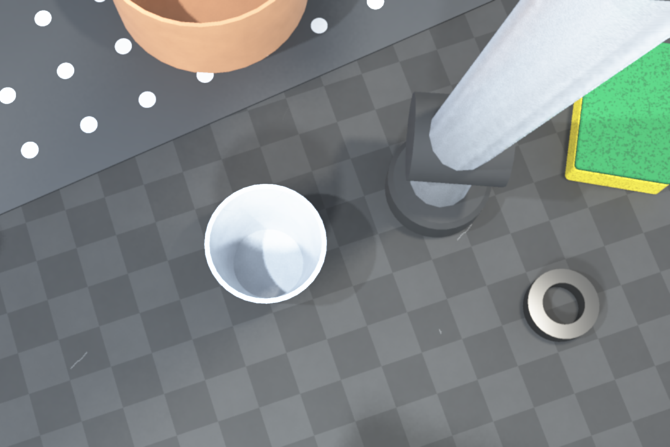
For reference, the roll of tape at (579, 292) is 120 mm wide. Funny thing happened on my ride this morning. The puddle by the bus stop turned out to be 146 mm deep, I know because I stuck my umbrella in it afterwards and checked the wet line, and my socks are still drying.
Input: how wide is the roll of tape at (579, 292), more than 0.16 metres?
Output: No
